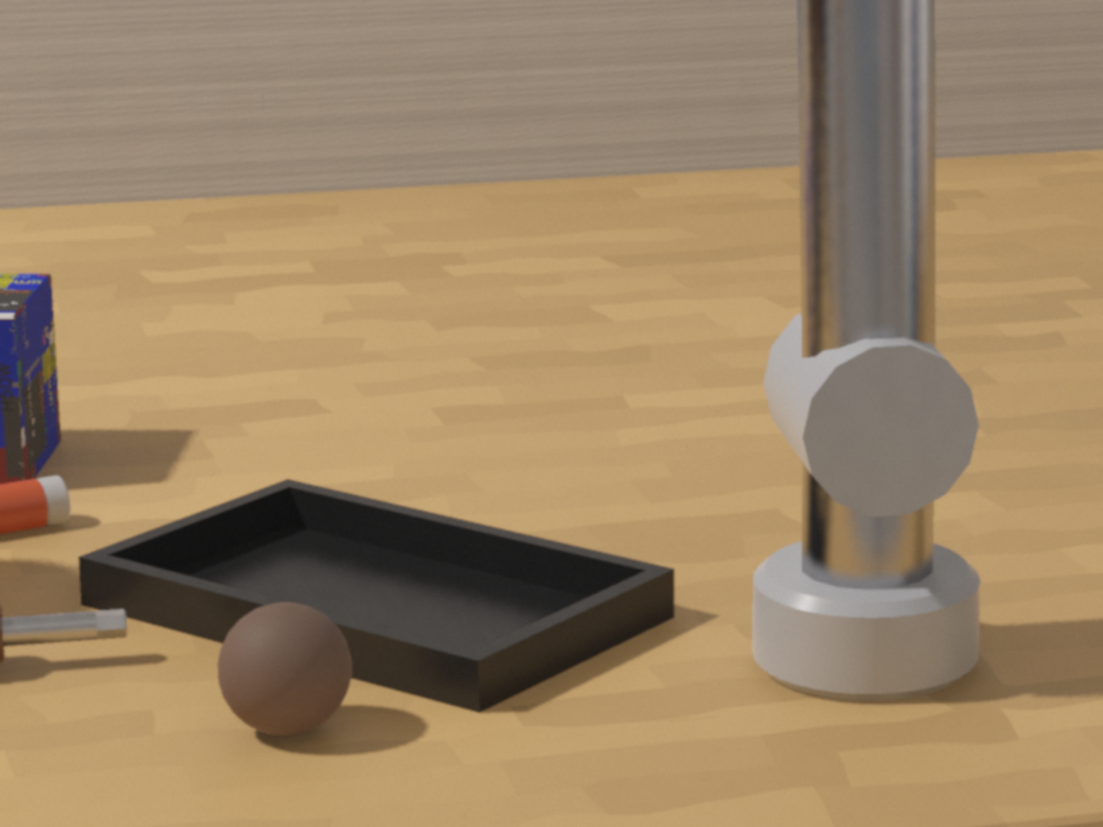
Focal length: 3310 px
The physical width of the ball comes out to 42 millimetres.
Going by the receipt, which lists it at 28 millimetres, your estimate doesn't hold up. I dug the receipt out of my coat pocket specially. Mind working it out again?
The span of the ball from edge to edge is 28 millimetres.
